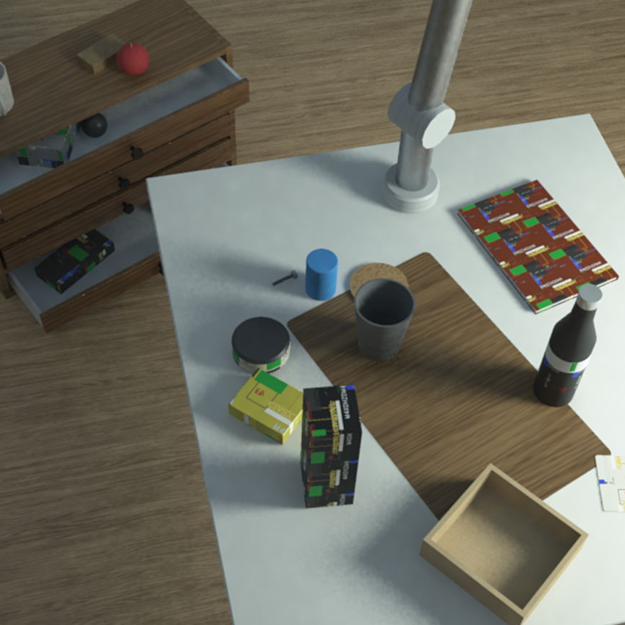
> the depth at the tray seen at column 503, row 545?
1.43 m
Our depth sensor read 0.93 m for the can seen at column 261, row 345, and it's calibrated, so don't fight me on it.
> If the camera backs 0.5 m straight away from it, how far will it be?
1.43 m
